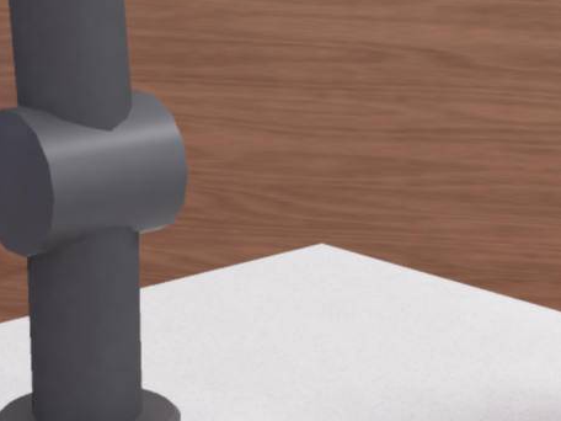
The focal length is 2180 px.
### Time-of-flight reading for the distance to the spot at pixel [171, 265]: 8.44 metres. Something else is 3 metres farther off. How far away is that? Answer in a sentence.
Going by the figure you gave, it's 11.44 metres.

